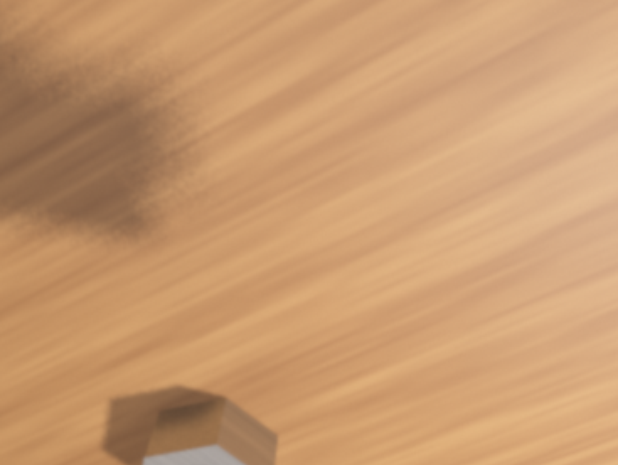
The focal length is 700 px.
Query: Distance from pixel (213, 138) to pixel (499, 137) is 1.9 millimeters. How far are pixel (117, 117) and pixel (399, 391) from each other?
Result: Somewhere around 114 millimeters.
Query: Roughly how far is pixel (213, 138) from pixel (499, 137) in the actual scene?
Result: It looks closer to 71 millimeters, so I'd double-check that 1.9 millimeters.
